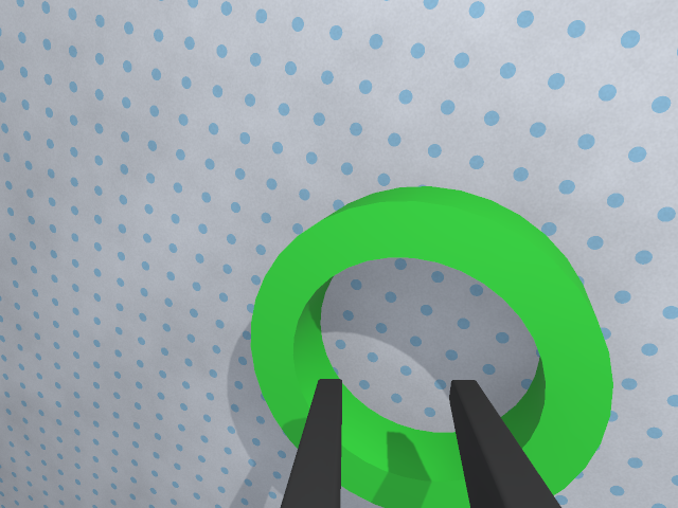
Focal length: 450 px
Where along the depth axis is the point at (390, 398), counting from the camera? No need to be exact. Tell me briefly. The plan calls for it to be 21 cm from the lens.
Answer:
Somewhere near 17 cm.
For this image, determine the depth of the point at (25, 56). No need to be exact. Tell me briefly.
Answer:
Looks like 18 cm.
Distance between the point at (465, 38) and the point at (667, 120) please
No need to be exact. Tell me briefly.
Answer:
I'd say 6 cm.
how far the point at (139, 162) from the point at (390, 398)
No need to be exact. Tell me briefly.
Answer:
They're about 13 cm apart.
